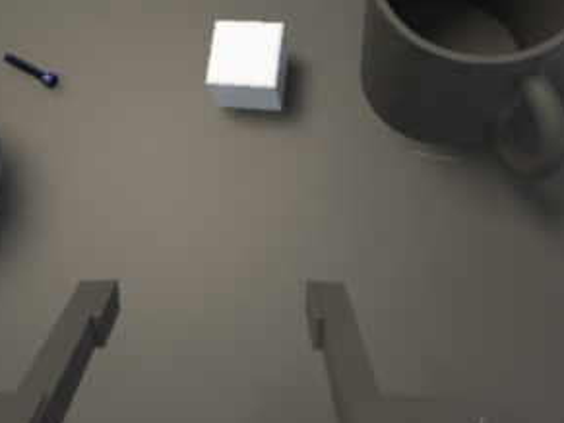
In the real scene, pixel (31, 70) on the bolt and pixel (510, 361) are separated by 29.4 centimetres, point to point.
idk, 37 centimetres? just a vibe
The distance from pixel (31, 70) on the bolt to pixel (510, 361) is 29.4 centimetres.
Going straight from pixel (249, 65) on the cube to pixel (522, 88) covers 12.6 centimetres.
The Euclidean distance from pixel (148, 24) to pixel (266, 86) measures 10.1 centimetres.
